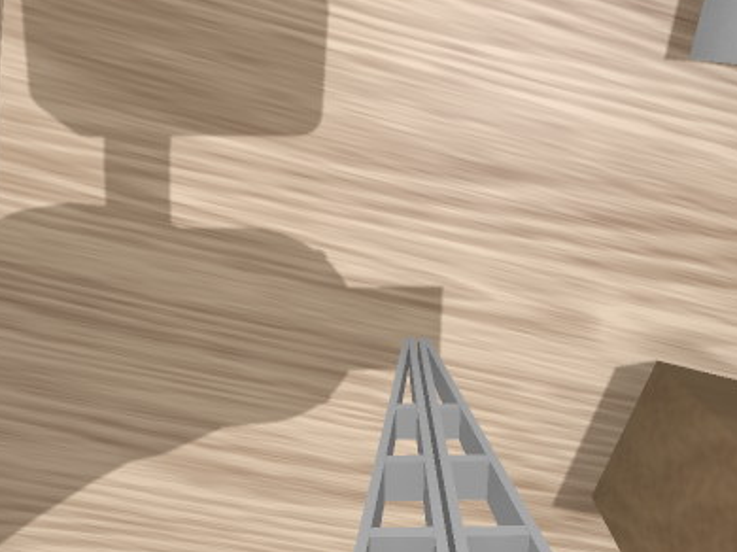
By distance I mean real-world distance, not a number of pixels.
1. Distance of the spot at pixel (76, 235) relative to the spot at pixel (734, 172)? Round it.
17 centimetres
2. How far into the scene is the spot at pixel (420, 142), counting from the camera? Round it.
13 centimetres
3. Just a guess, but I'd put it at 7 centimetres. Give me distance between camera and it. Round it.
13 centimetres
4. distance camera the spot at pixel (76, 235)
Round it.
14 centimetres
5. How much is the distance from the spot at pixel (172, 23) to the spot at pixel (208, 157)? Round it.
3 centimetres
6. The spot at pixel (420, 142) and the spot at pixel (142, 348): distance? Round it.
9 centimetres
